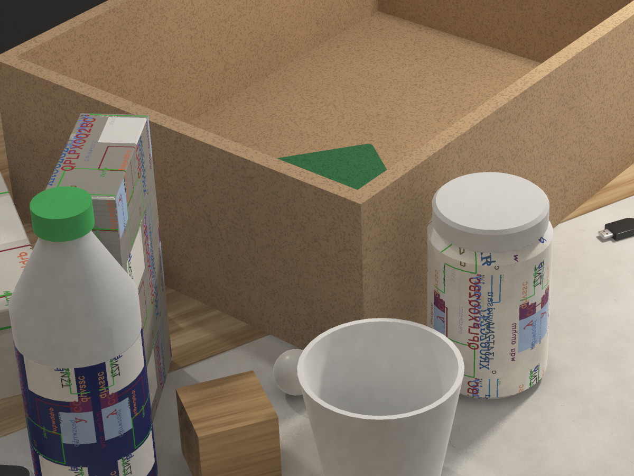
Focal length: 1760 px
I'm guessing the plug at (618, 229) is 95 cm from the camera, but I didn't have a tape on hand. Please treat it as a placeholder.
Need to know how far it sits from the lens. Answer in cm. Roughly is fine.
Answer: 115 cm.
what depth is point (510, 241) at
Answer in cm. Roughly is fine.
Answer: 95 cm.
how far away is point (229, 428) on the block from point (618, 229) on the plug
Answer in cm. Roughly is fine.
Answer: 34 cm.
